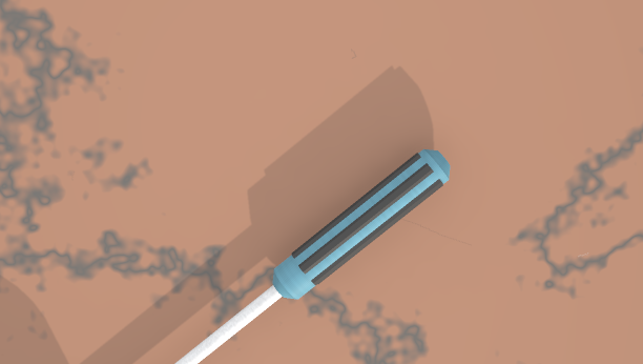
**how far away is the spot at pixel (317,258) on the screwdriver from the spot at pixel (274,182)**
2.6 cm

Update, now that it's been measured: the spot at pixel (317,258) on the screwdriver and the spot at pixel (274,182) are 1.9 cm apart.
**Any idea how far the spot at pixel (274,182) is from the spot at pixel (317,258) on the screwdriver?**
1.9 cm

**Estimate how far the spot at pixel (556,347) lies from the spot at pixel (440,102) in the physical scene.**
Straight line: 6.5 cm.

